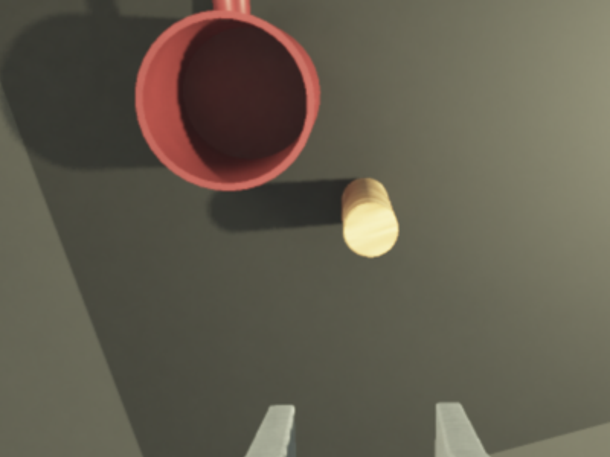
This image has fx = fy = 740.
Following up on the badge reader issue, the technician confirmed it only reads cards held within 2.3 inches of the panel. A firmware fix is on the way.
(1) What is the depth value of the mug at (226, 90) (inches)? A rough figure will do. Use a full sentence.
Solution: In camera coordinates, the mug at (226, 90) has a depth of 16 inches.
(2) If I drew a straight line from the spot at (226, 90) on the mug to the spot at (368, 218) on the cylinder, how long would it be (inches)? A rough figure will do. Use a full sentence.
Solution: Going straight from the spot at (226, 90) on the mug to the spot at (368, 218) on the cylinder covers 5 inches.
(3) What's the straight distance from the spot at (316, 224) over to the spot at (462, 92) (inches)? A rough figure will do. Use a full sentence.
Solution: The direct distance between the spot at (316, 224) and the spot at (462, 92) works out to 4 inches.
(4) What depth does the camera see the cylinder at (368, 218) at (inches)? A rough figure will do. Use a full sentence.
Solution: The depth of the cylinder at (368, 218) is 13 inches.
